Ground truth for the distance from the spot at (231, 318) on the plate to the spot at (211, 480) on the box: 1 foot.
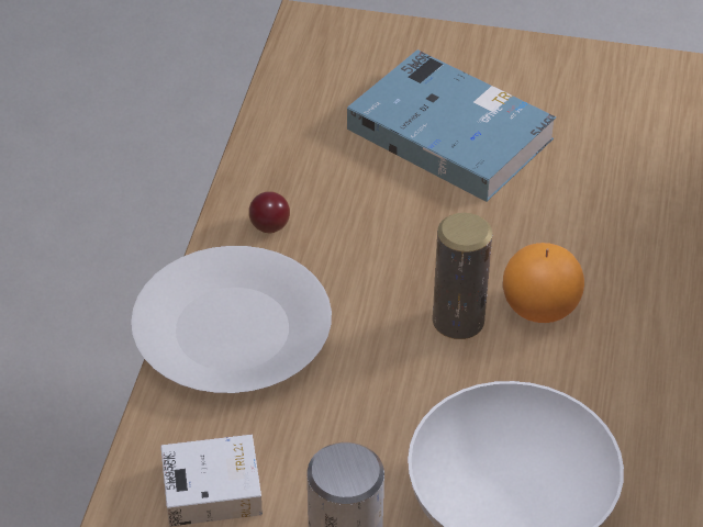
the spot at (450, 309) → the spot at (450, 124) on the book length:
1.3 feet
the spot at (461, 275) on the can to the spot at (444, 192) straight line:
1.1 feet
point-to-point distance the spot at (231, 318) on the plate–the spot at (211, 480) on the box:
1 foot
